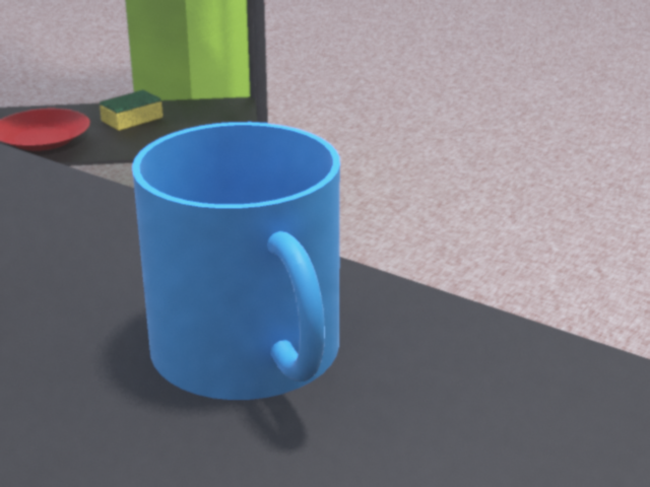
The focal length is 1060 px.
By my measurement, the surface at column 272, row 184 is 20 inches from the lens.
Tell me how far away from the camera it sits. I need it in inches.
20 inches
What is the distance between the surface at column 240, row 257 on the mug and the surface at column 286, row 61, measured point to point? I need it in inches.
99 inches
